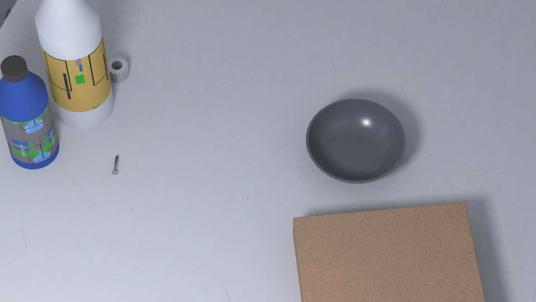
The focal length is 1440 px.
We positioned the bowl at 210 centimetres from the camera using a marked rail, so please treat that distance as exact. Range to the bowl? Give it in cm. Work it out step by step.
Depth = 210.0 cm (from the question)
Answer: 210.0 cm
